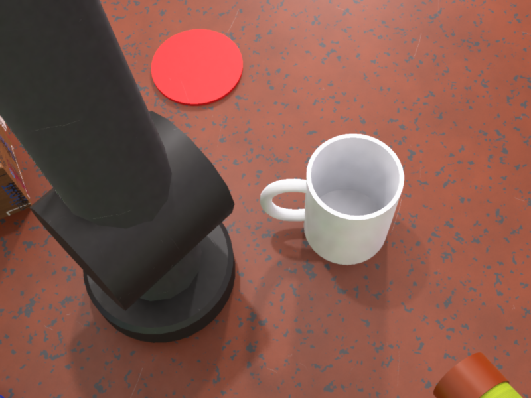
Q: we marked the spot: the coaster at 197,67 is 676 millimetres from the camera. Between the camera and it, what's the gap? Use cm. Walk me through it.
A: Distance from the camera ≈ 67.6 cm (from the question)
No estimate is needed, so the answer is 67.6 cm.
